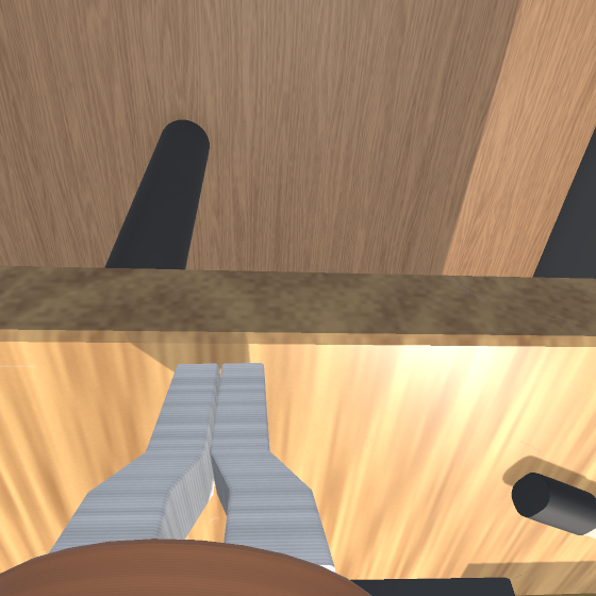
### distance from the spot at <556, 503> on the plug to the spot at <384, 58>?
Approx. 86.7 cm

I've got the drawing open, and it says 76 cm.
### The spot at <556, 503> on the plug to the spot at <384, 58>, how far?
76 cm

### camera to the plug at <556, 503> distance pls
Approx. 13.6 cm

